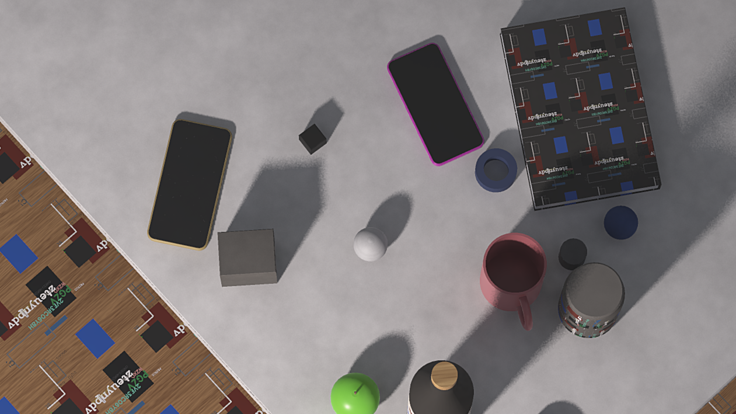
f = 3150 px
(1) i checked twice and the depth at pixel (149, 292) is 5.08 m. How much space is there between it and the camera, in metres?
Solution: 5.08
